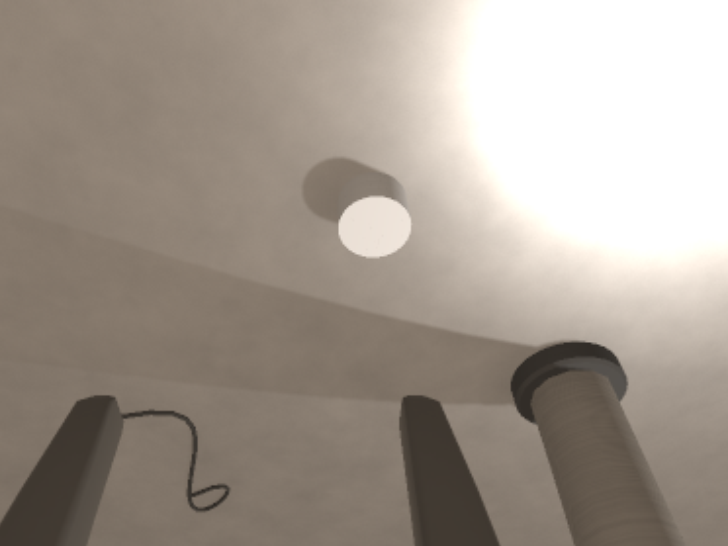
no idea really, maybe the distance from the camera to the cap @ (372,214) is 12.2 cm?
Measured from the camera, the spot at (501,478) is 61.4 cm away.
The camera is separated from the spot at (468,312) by 46.9 cm.
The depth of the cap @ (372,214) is 37.3 cm.
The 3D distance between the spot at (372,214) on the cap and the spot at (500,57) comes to 11.3 cm.
